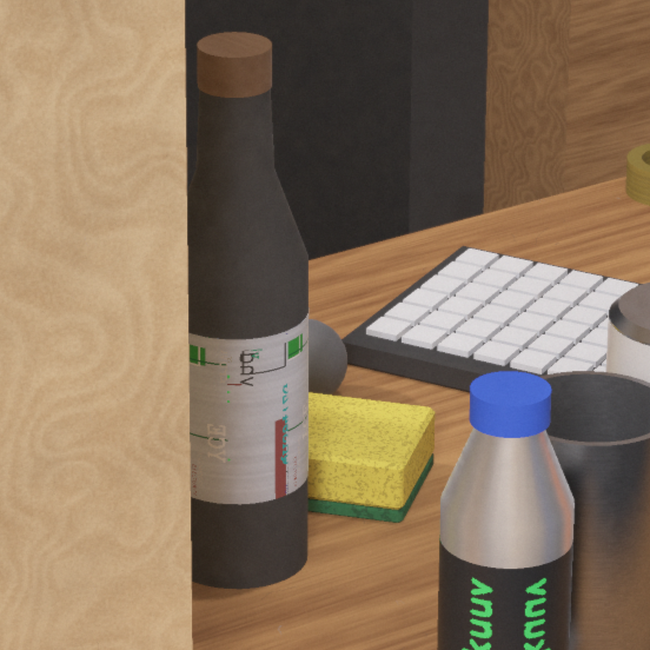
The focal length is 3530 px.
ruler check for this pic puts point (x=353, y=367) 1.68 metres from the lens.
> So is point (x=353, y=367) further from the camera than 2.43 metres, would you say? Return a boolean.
false
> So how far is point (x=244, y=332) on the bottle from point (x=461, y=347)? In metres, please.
0.25
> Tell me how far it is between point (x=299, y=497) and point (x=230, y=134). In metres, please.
0.17
